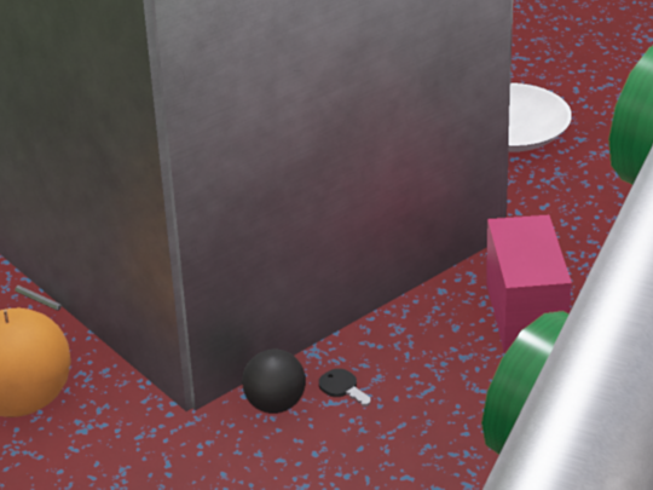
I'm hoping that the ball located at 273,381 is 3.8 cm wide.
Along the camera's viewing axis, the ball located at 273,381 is 106.4 cm out.
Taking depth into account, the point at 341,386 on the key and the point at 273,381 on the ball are 6.3 cm apart.
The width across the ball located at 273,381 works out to 4.3 cm.
